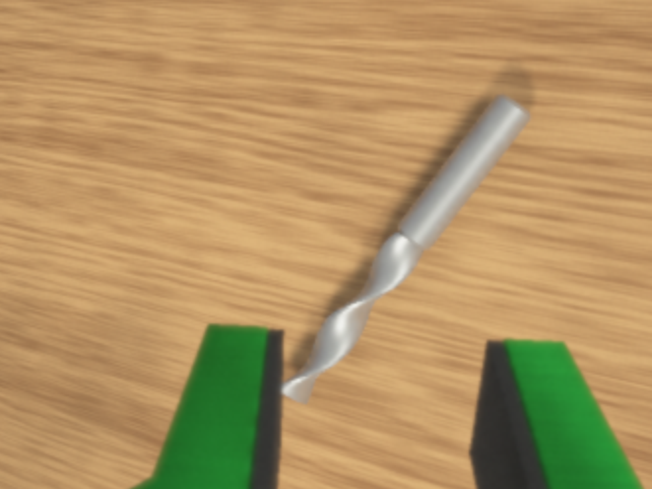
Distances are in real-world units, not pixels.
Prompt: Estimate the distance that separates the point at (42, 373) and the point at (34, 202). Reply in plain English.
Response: The point at (42, 373) and the point at (34, 202) are 54 millimetres apart.

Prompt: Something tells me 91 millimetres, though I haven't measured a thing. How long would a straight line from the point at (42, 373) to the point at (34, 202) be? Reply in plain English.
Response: Measured point to point, the point at (42, 373) and the point at (34, 202) are 54 millimetres apart.

